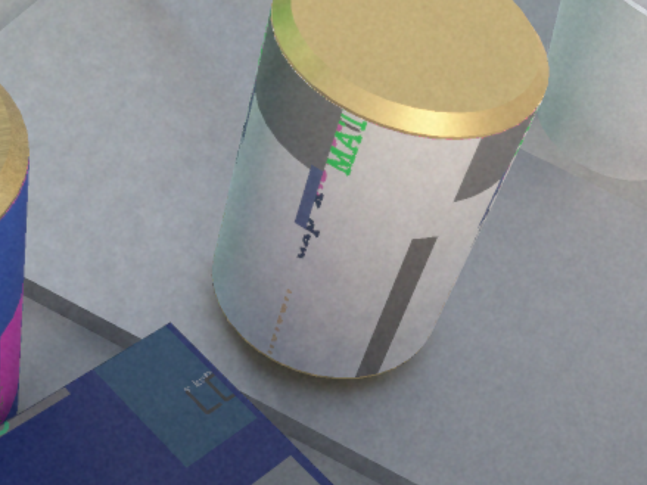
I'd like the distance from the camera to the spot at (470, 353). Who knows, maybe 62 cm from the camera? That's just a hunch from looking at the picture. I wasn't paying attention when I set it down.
38 cm
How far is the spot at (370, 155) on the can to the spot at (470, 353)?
11.3 cm
